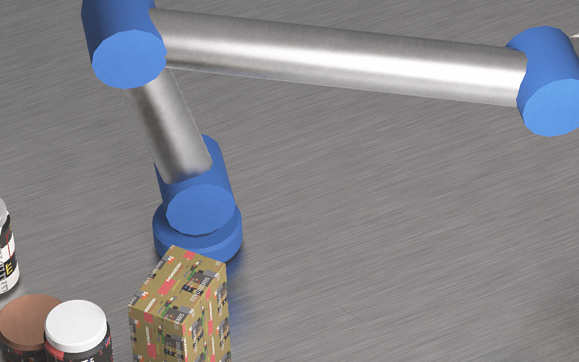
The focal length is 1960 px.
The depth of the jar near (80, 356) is 207 cm.
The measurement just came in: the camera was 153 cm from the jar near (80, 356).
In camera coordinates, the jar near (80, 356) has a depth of 153 cm.
